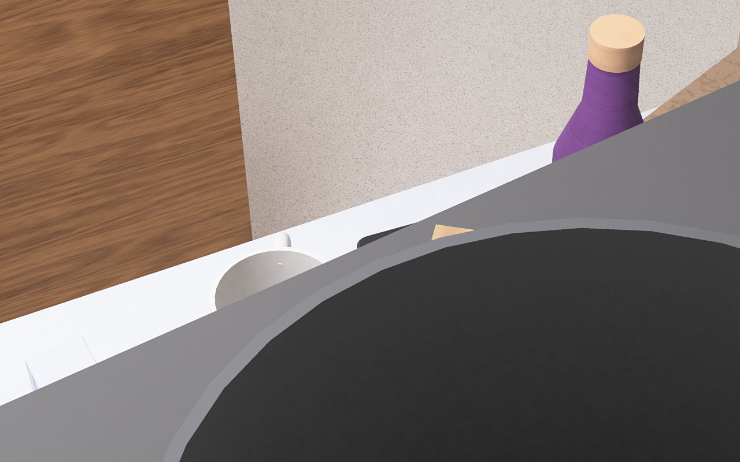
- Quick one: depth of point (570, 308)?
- ~14.1 inches
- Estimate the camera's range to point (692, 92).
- ~42.6 inches
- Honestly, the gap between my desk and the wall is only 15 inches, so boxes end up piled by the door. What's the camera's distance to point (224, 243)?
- ~75.3 inches
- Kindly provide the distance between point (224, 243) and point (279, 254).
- ~35.8 inches
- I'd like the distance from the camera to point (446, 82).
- ~98.1 inches
